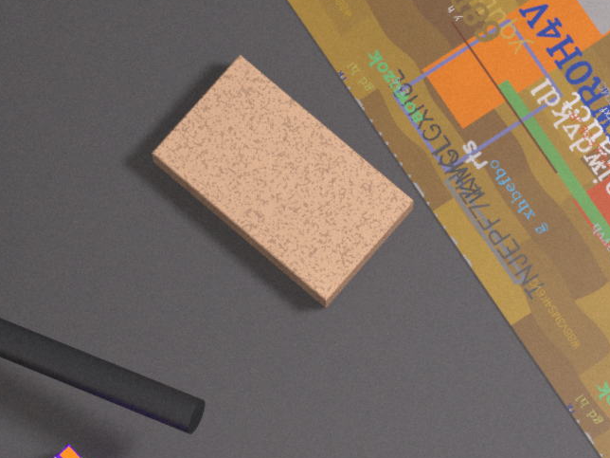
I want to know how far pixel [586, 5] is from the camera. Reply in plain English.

Maybe 3.08 m.

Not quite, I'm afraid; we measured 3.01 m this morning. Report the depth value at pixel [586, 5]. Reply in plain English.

It's 3.01 m, as stated.

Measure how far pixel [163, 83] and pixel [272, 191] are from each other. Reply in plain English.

It comes to 0.1 m.

